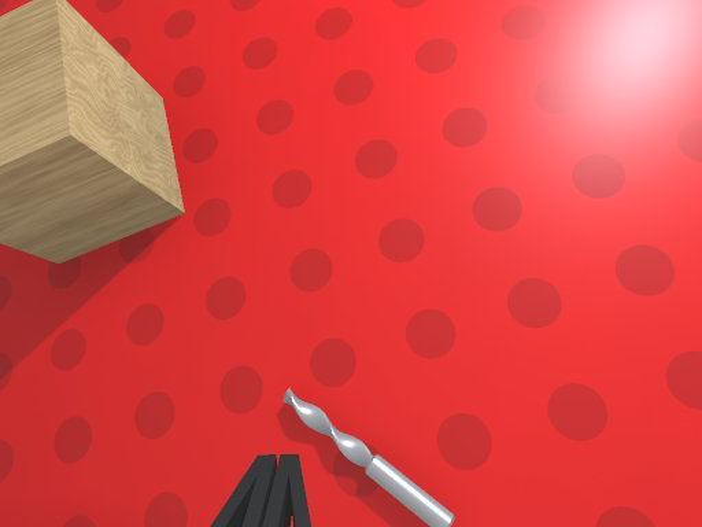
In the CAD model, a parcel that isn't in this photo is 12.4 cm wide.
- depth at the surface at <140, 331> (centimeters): 19.1
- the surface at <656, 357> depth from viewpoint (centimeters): 14.7
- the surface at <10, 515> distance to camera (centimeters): 18.2
